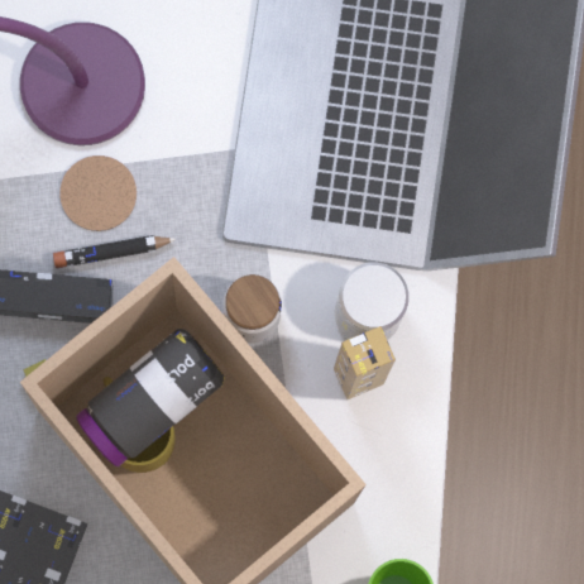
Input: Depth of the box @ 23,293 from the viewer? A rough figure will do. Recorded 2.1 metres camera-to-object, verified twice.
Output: 2.1 metres
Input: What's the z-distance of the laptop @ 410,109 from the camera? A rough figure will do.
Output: 2.2 metres
